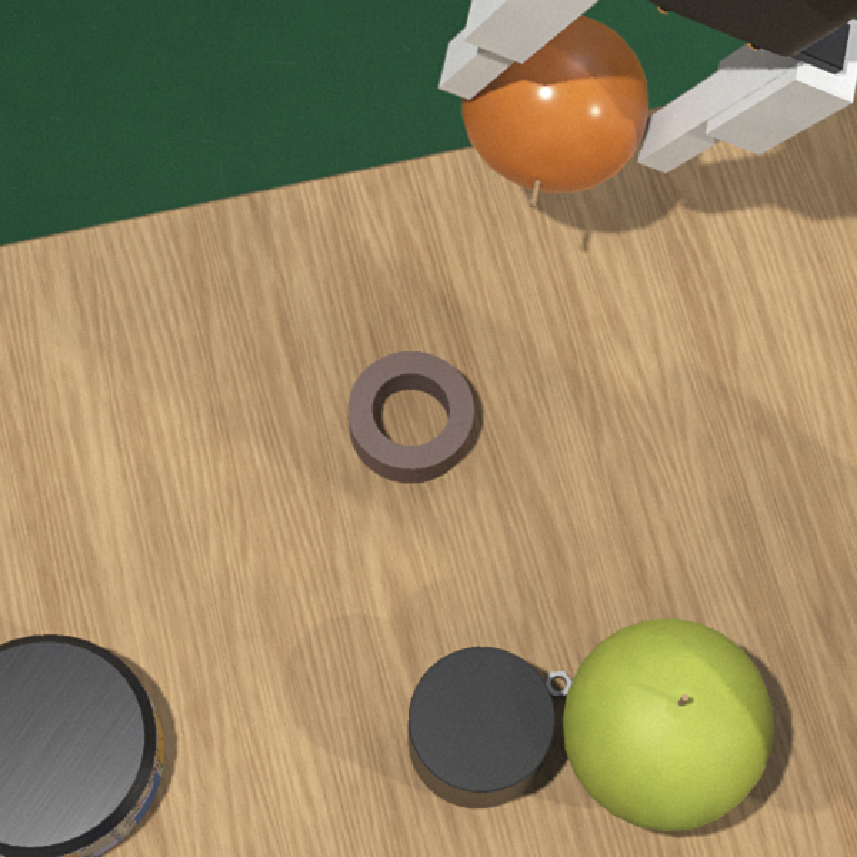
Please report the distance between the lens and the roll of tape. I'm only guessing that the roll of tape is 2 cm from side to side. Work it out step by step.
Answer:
Actual span: about 5.1 cm
Opposite edges: (349, 417), (473, 417)
Apparent span = 473 - 349 = 124 px
Focal length: about 1920 px
Depth = focal length * actual span / apparent span = 1920 * 5.1 / 124 = 79.0 cm
